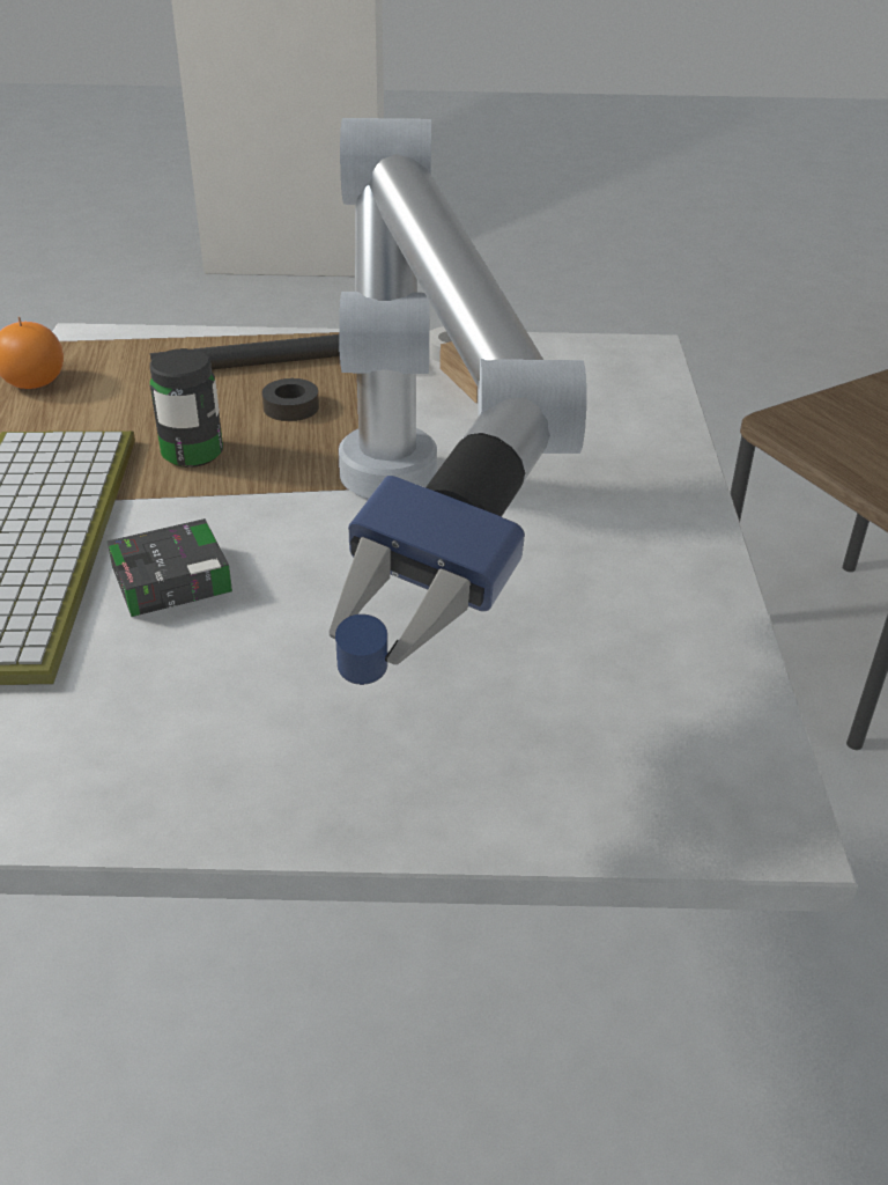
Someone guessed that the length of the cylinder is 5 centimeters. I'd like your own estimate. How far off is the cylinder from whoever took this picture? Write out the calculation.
Physical size: about 4.3 cm
Opposite edges: (360, 614), (362, 684)
Apparent size = sqrt((362 - 360)^2 + (684 - 614)^2) = 70 px
Focal length: about 1160 px
Distance from the camera = focal length * physical size / apparent size = 1160 * 4.3 / 70 = 71.3 cm
